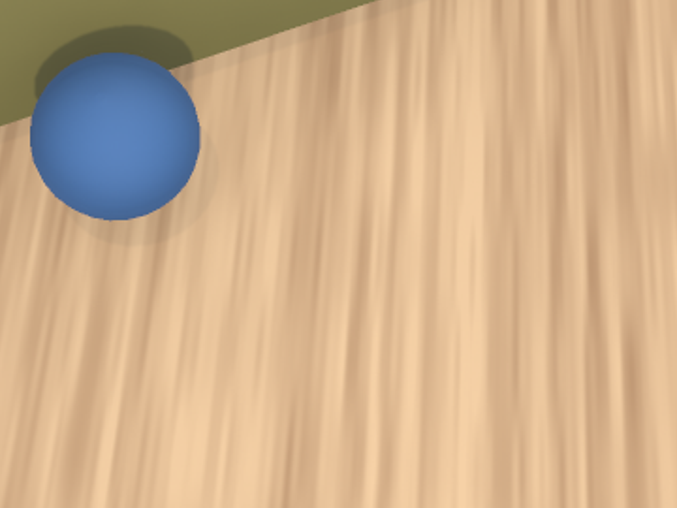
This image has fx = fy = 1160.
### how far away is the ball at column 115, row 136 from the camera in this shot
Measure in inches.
8.8 inches

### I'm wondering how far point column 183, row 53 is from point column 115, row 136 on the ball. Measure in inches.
1.8 inches

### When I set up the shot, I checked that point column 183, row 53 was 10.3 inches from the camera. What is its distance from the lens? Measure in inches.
10.3 inches

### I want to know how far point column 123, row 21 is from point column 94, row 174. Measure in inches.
1.4 inches

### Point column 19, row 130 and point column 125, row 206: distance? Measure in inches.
1.8 inches

